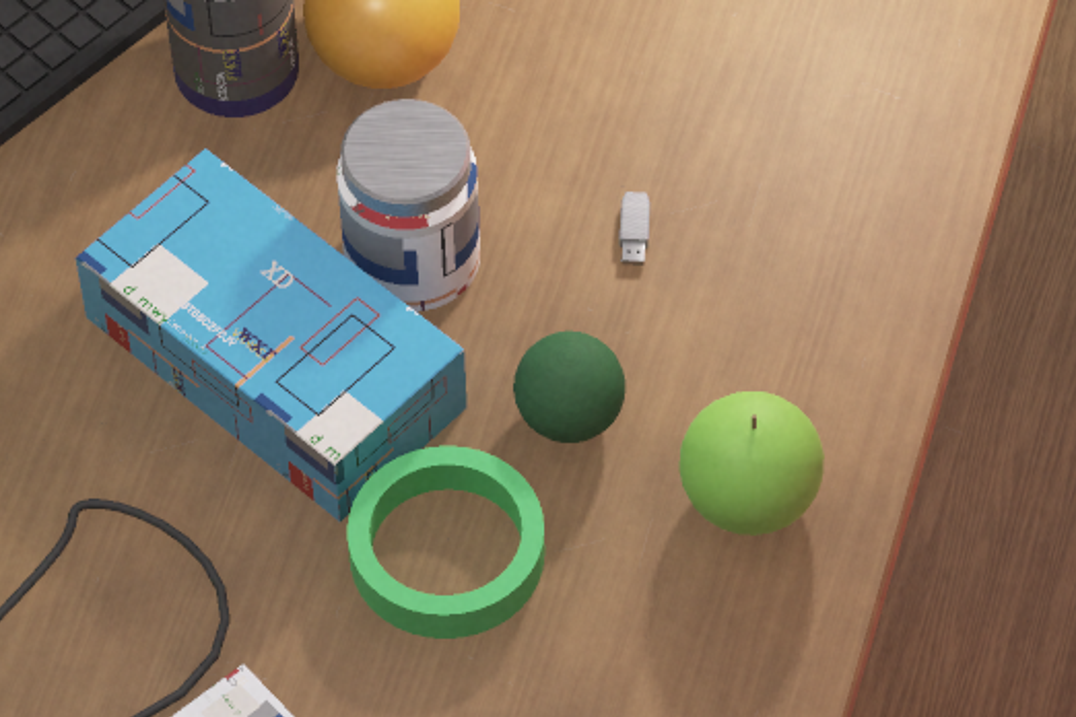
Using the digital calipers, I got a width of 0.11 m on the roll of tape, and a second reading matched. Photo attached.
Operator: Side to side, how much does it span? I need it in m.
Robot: 0.11 m.
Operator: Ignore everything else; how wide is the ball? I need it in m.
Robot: 0.06 m.
